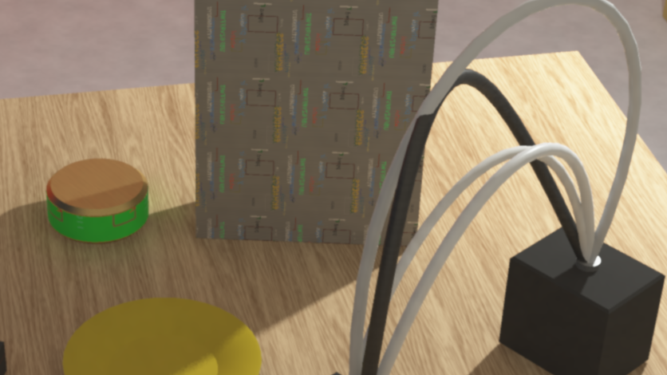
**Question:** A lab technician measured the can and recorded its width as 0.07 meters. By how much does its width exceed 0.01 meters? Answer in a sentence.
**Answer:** Going by the figure you gave, it's 0.06 meters.

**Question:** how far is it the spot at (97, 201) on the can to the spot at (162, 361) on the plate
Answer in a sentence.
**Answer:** It comes to 0.15 meters.

